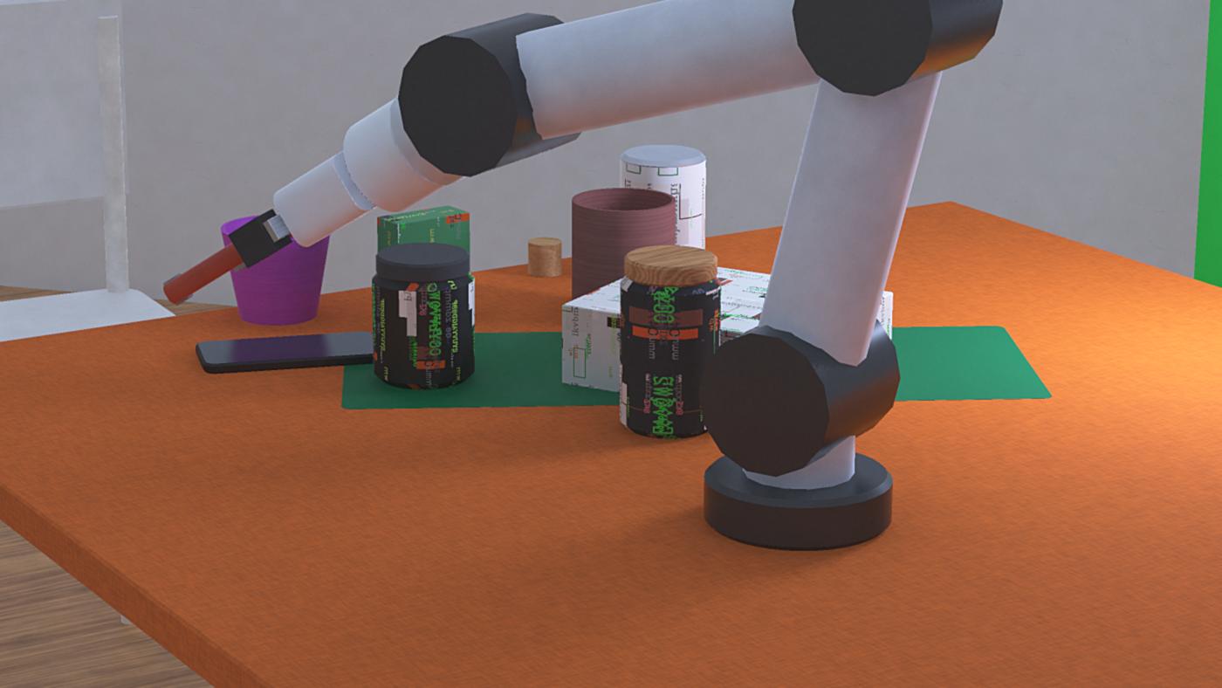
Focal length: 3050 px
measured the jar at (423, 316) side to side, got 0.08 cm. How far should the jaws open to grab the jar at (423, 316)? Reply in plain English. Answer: Roughly 0.08 m. The 0.08 cm figure must have the wrong number or unit.
